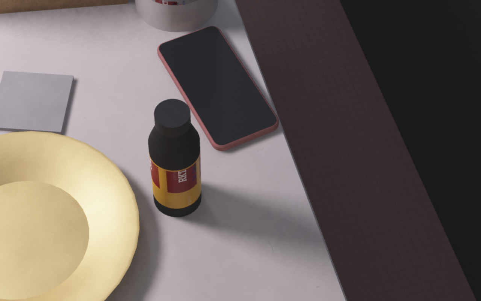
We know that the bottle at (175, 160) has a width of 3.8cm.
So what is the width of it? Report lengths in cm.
3.8cm.
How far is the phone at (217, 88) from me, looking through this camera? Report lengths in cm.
87cm.
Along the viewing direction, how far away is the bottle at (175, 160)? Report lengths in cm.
73.8cm.
